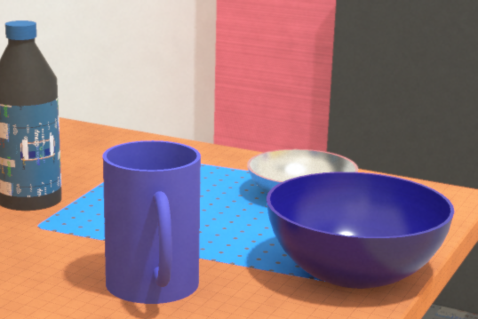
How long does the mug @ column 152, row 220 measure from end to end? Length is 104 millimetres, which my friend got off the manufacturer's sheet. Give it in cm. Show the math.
Actual span ≈ 10.4 cm (as stated)
No estimate is needed, so the answer is 10.4 cm.
